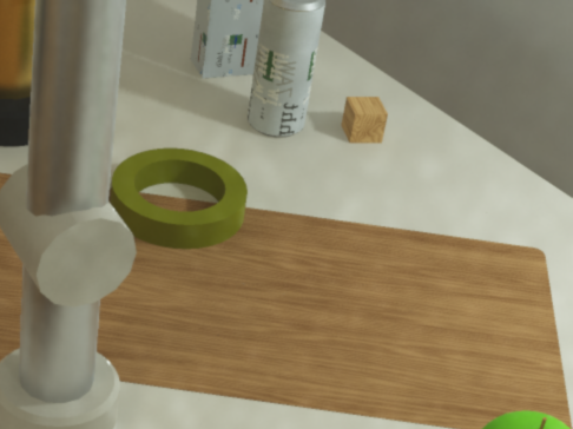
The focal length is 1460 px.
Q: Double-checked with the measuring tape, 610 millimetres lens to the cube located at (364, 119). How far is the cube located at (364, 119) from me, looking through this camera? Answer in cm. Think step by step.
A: Distance from the camera = 61.0 cm (as stated)
There's nothing to calculate: the depth is 61.0 cm.
